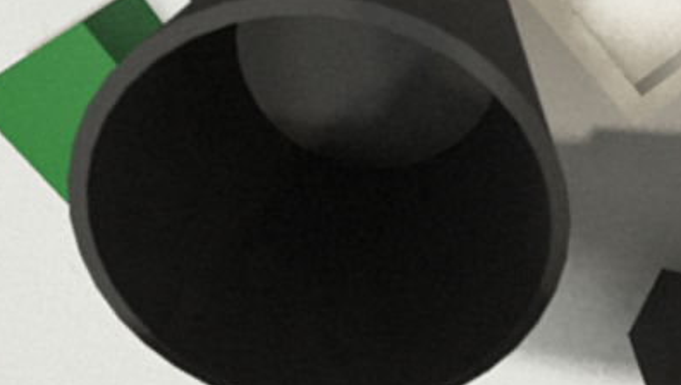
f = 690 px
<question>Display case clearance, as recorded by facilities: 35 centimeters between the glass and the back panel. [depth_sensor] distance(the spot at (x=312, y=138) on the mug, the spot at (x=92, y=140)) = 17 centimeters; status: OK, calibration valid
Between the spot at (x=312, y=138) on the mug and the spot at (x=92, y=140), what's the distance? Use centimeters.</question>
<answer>17</answer>
